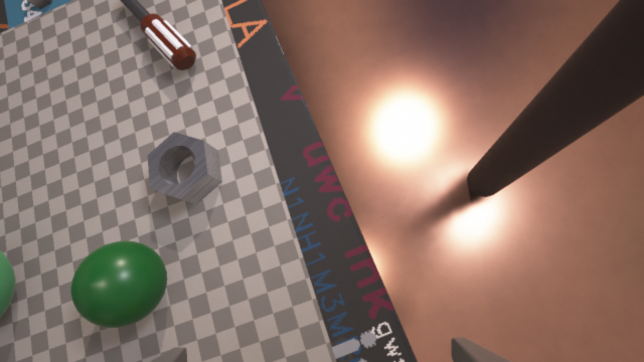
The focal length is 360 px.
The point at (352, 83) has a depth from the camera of 1106 millimeters.
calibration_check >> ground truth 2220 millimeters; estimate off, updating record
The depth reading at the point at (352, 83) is 2220 millimeters.
